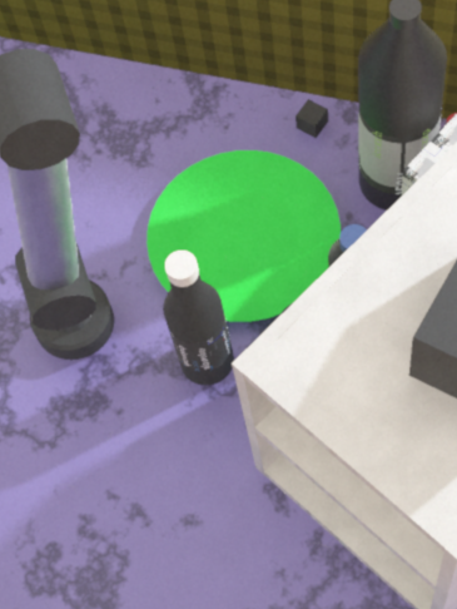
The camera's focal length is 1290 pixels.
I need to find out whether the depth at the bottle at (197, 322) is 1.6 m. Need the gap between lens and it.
1.28 m
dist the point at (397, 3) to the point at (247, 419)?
0.42 m
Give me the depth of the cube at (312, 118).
1.52 m
